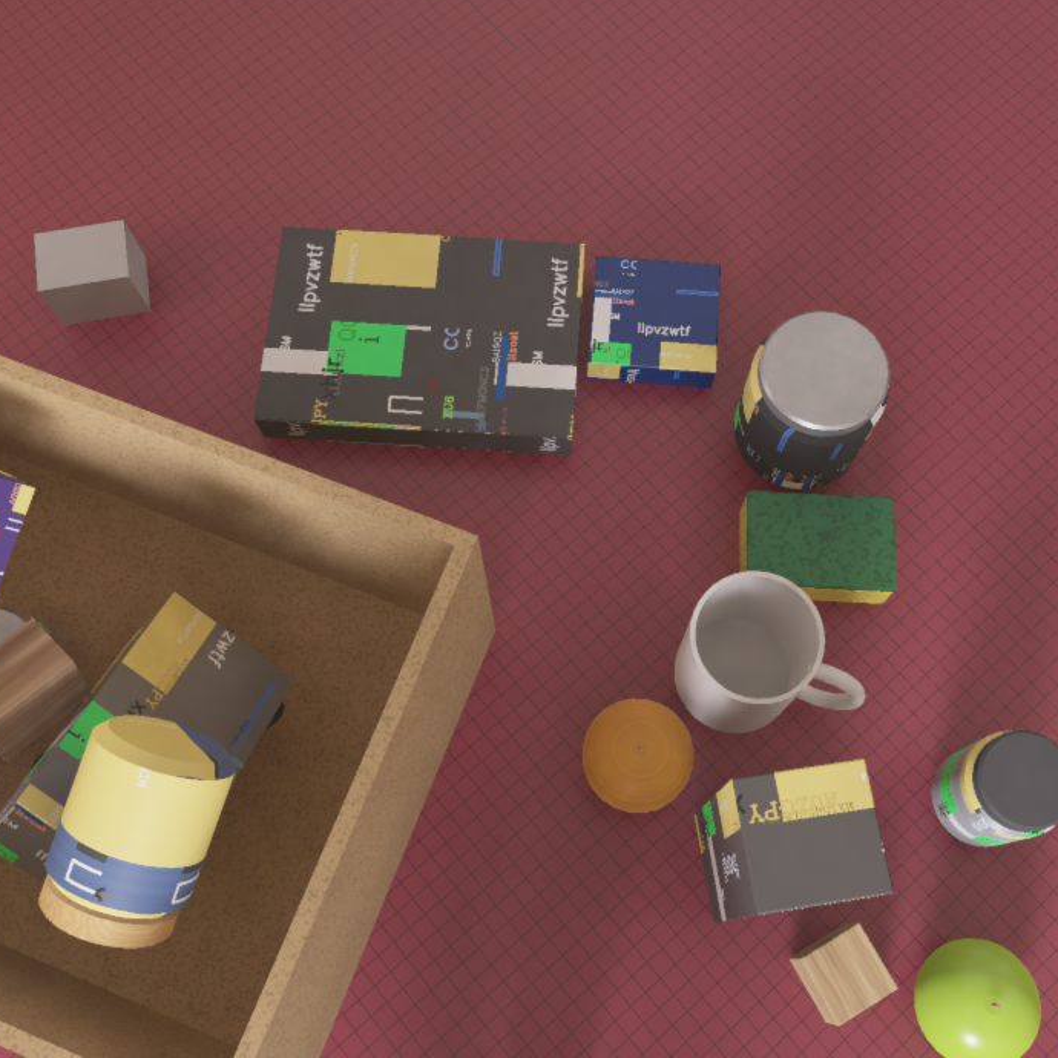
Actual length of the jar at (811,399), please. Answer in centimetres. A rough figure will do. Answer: 12
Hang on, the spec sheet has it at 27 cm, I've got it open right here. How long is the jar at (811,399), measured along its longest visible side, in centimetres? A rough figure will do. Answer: 27
